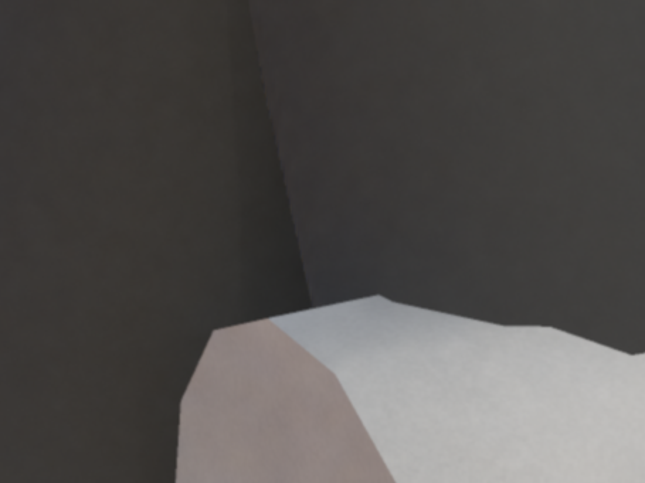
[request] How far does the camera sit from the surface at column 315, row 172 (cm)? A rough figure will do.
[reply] Approximately 44 centimetres.
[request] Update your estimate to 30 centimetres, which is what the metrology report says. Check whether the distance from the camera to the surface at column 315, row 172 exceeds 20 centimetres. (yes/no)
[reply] yes
